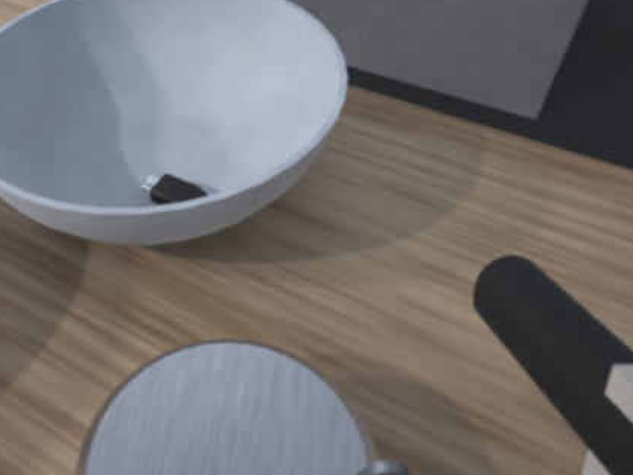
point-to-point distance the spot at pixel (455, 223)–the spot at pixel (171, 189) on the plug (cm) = 12.4
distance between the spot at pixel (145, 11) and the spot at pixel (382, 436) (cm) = 23.5
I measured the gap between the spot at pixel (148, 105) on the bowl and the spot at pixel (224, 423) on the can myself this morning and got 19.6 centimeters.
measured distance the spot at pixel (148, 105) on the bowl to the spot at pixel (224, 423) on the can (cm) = 19.6
